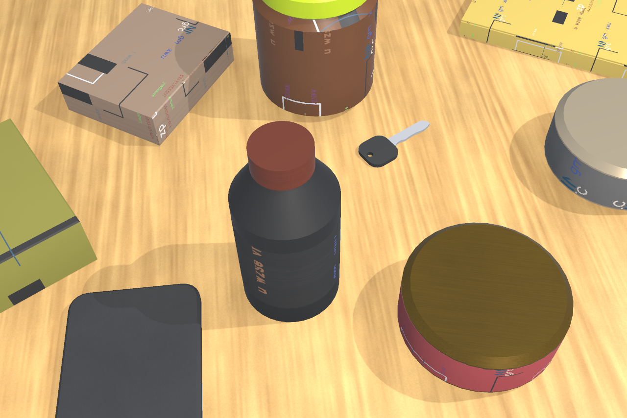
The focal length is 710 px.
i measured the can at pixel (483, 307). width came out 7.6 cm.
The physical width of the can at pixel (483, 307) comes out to 7.6 cm.
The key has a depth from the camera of 41.8 cm.
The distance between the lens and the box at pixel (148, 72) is 42.8 cm.
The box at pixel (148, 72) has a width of 8.9 cm.
